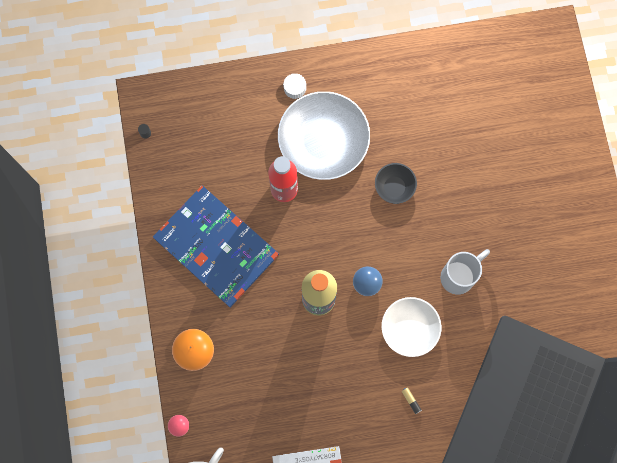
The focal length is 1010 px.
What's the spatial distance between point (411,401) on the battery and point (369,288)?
Straight-line distance, point (411,401) on the battery to point (369,288): 0.22m.
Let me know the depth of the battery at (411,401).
The battery at (411,401) is at a depth of 1.89m.
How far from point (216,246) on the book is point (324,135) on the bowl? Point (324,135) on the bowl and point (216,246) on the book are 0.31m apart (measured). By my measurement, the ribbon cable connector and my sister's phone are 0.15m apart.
As the crow flies, point (324,135) on the bowl to point (216,246) on the book is 0.31m.
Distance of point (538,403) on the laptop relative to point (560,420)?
The distance from point (538,403) on the laptop to point (560,420) is 0.05m.
